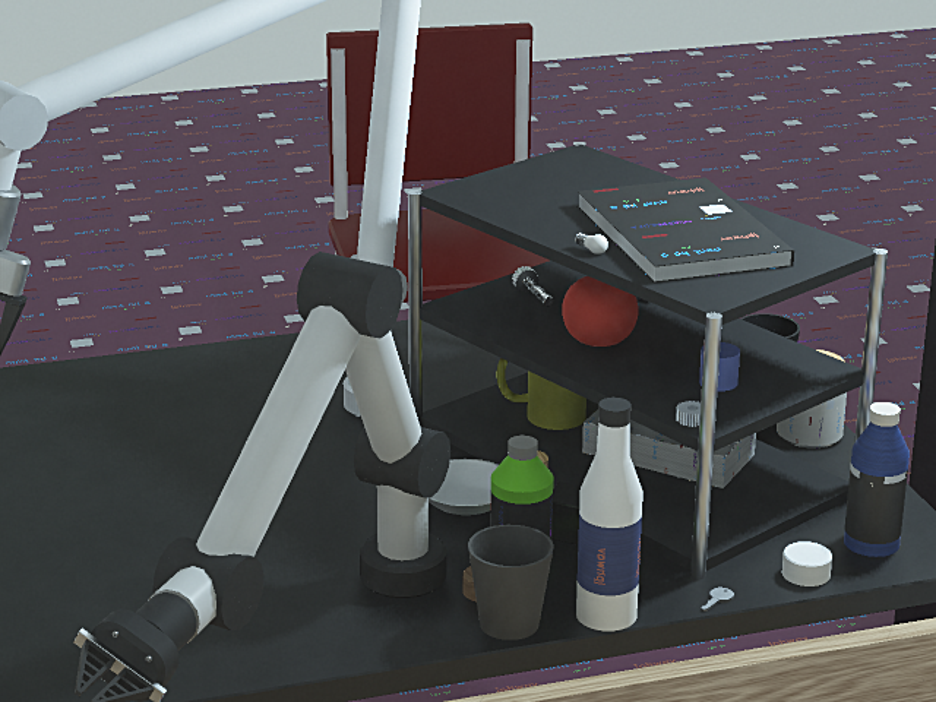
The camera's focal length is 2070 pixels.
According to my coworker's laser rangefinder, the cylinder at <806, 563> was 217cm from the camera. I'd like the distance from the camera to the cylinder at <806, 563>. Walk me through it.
Distance ≈ 217.0 cm, as given
So the depth is 217.0 cm.
